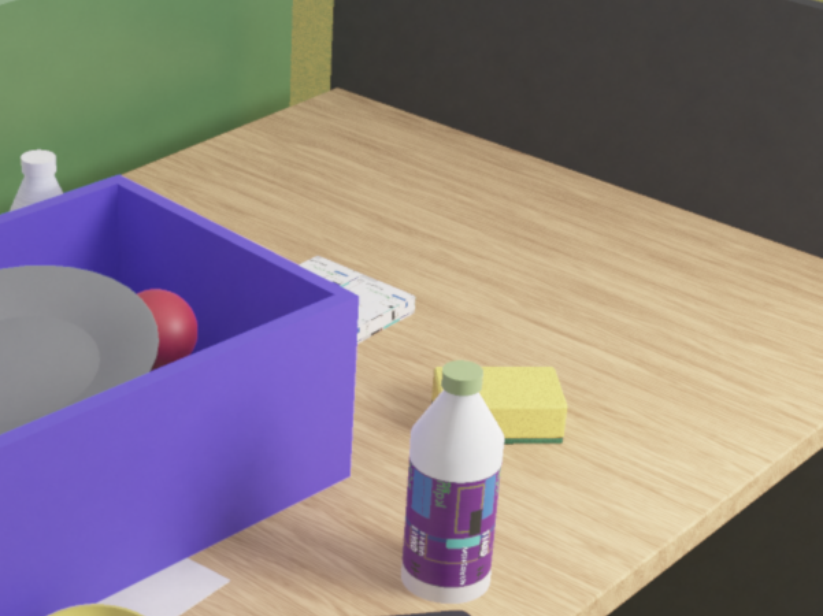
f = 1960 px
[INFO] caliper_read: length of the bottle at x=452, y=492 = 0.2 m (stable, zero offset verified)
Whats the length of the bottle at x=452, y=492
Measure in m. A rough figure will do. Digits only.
0.2
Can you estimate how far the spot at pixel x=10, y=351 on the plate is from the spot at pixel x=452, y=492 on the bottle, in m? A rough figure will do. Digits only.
0.4
